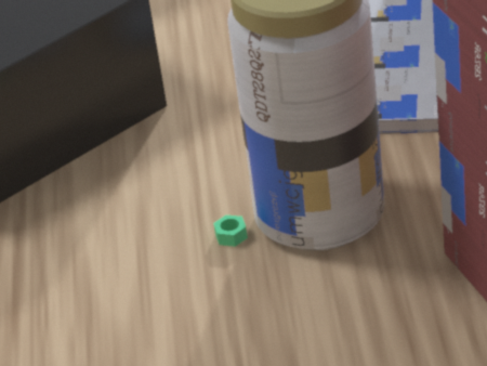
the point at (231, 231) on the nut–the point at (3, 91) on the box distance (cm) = 14.9
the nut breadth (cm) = 1.6
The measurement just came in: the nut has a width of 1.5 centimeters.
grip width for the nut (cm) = 1.5
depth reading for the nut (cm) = 85.1
